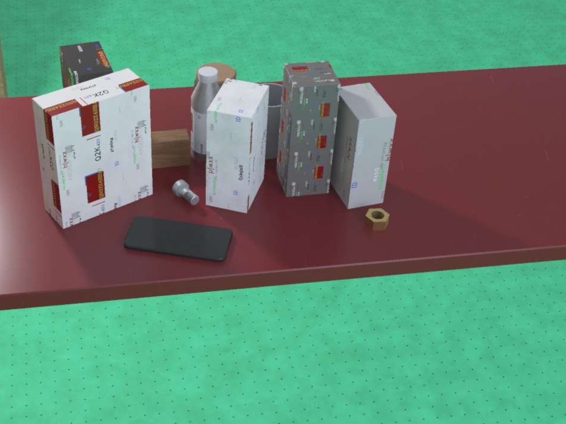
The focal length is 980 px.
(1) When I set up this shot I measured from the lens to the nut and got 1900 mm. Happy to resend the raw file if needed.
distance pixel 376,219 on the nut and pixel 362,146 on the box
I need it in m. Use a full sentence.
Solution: The segment joining pixel 376,219 on the nut and pixel 362,146 on the box has a length of 0.15 m.
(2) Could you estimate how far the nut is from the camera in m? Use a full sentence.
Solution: Measured from the camera, the nut is 1.9 m away.
